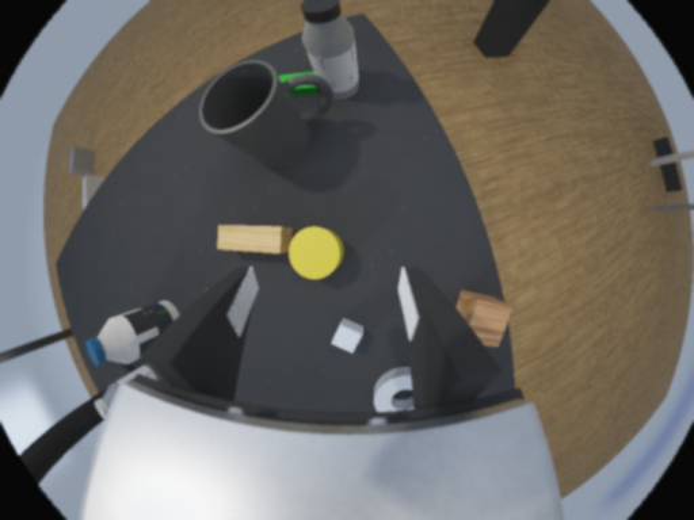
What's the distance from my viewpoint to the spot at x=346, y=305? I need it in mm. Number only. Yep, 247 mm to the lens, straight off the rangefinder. 247
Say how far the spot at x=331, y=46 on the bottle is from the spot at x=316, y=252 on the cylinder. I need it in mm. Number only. 184
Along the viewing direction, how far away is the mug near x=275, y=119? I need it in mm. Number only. 156
